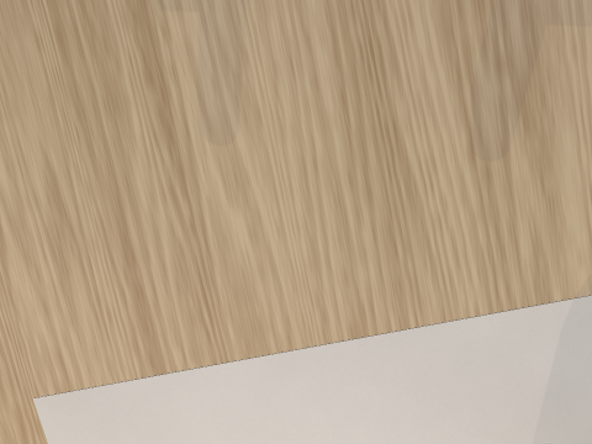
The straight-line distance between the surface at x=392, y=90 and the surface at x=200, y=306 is 8.6 cm.
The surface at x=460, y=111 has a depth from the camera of 17.4 cm.
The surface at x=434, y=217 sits 18 cm from the camera.
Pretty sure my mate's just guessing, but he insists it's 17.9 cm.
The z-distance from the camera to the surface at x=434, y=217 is 18 cm.
